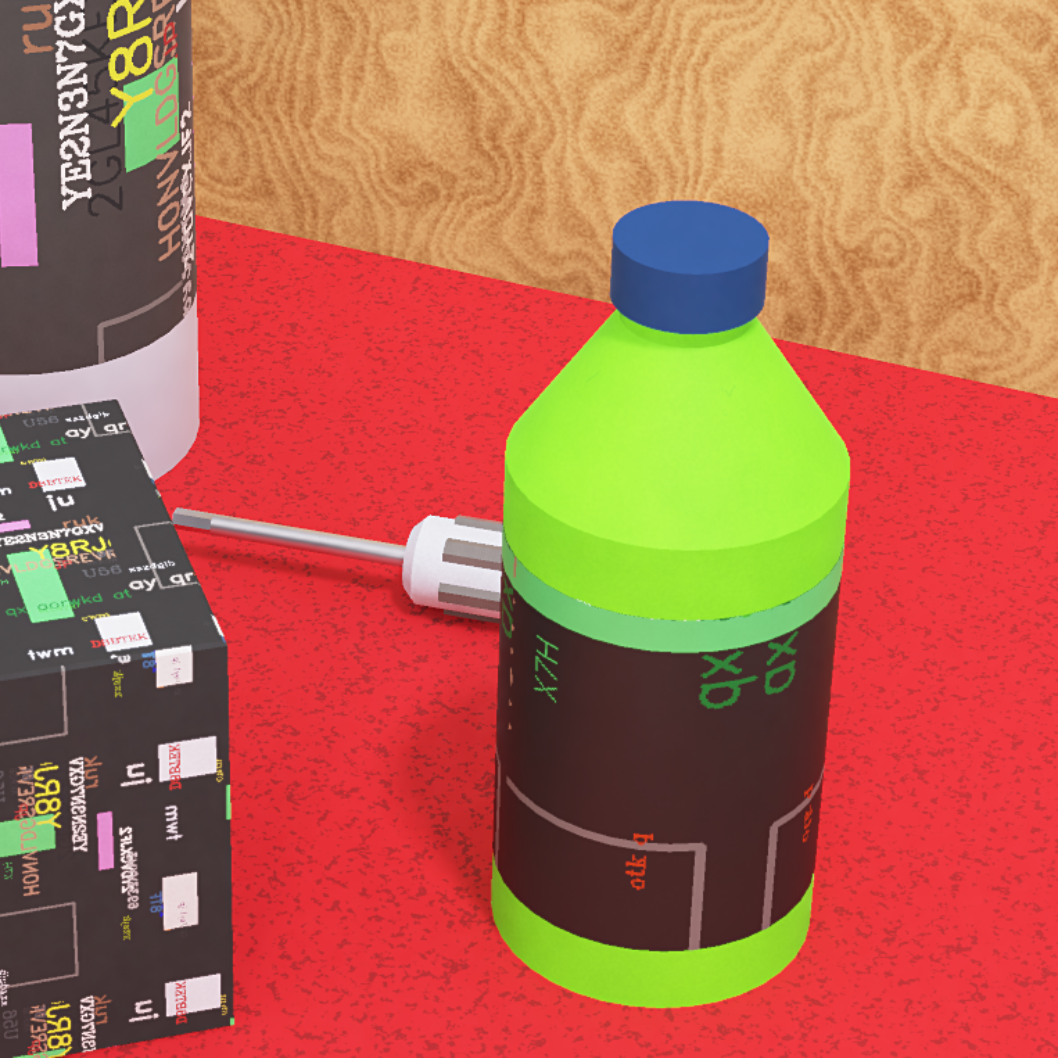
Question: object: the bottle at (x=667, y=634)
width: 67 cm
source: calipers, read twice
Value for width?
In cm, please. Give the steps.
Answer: 67 cm can't be right, so I'll go by the picture.
Depth ≈ 74.2 cm
Edge pixels: (501, 597), (837, 610)
Size in the image = √((837 - 501)² + (610 - 597)²) = 336 px
Focal length ≈ 3720 px
Actual size = depth × size in the image / focal length = 74.2 × 336 / 3720 = 6.7 cm
